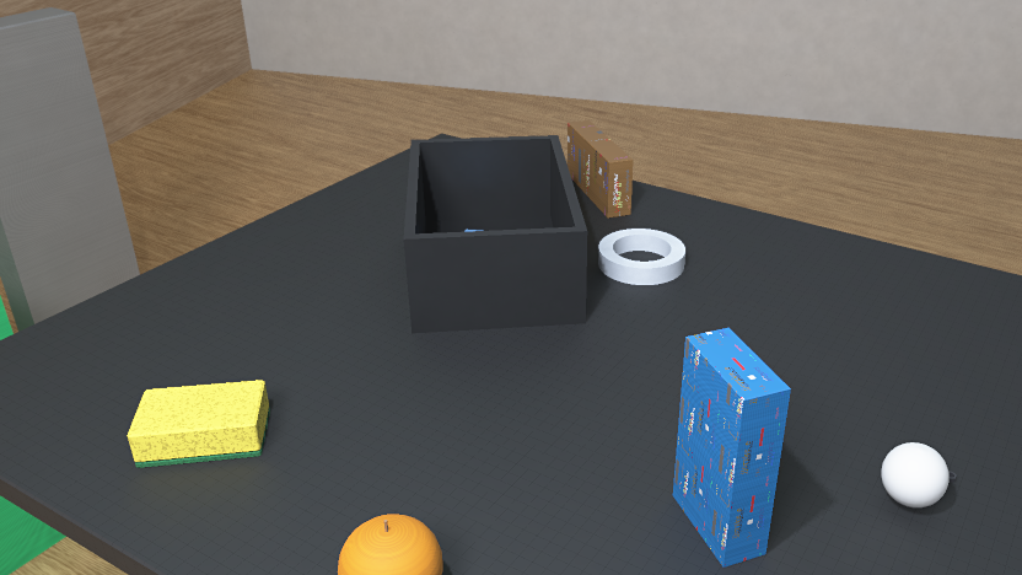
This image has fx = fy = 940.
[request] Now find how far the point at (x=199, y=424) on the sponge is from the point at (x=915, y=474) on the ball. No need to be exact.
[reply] about 64 cm
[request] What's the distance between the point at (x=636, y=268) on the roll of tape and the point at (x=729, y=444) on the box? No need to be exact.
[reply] about 47 cm
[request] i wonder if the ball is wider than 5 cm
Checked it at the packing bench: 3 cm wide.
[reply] no
